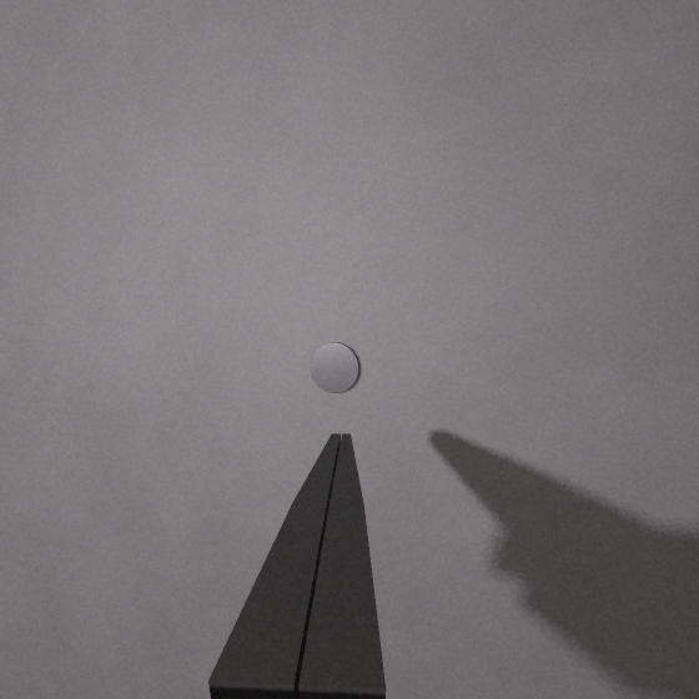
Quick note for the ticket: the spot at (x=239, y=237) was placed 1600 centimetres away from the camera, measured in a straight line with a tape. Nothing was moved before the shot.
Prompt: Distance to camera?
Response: It looks closer to 22.3 centimetres, so I'd double-check that 1600 centimetres.

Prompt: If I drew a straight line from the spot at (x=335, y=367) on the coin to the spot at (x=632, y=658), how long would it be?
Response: 17.7 centimetres

